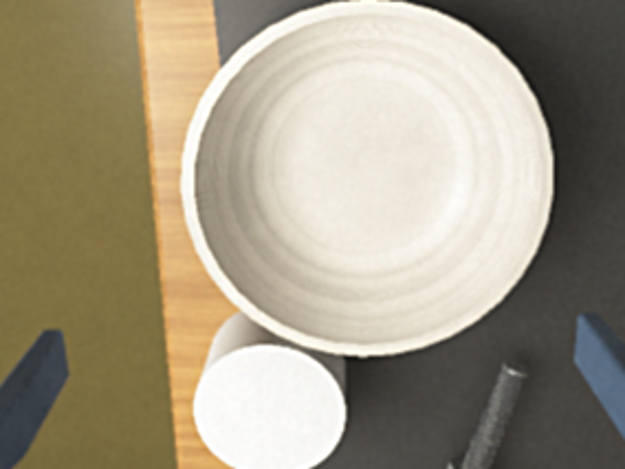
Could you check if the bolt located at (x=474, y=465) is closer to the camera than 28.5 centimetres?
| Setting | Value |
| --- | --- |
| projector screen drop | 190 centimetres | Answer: yes
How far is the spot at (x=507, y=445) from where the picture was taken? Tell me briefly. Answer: About 25.6 centimetres from the camera.
